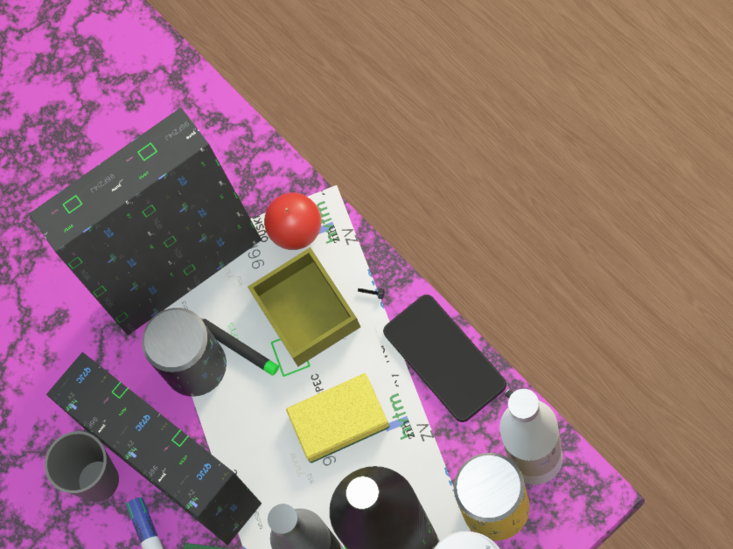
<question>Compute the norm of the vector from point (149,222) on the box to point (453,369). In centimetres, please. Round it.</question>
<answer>39cm</answer>
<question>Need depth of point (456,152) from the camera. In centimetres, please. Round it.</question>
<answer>315cm</answer>
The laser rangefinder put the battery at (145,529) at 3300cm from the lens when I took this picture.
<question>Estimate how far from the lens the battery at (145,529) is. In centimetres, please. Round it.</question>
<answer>I think there's been a mix-up: it looks like 207cm, not 3300cm.</answer>
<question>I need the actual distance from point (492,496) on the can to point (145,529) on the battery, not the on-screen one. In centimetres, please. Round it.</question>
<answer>40cm</answer>
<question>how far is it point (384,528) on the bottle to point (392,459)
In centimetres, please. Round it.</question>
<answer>29cm</answer>
